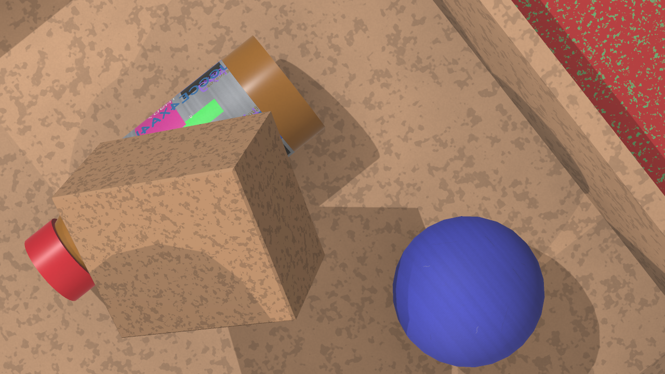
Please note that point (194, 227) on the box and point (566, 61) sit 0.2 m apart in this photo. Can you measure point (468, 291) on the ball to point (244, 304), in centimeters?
9 centimetres
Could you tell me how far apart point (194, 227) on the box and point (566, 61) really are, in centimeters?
20 centimetres
